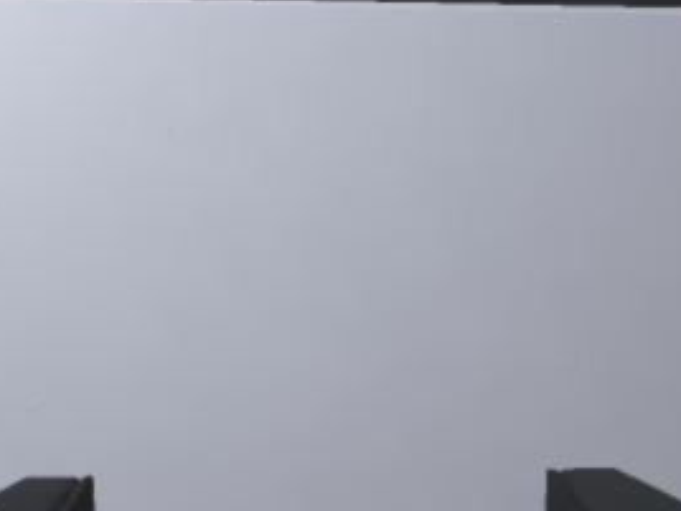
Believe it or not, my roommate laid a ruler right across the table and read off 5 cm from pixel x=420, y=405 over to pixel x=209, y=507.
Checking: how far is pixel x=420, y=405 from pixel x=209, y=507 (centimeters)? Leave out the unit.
5
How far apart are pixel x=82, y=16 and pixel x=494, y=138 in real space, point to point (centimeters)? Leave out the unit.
11.7
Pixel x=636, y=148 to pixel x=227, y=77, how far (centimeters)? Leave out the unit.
9
